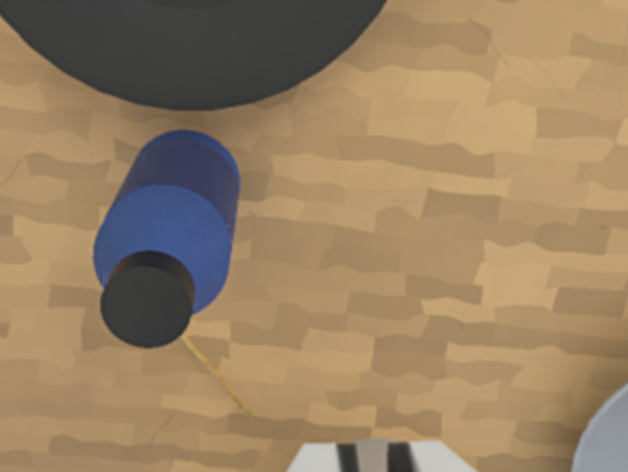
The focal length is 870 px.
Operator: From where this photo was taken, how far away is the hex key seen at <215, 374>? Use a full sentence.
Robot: The camera sees the hex key seen at <215, 374> at a depth of 43.3 centimetres.
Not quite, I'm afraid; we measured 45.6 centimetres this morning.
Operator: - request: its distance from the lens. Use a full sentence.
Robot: Relative to the camera, the hex key seen at <215, 374> sits at a depth of 45.6 centimetres.
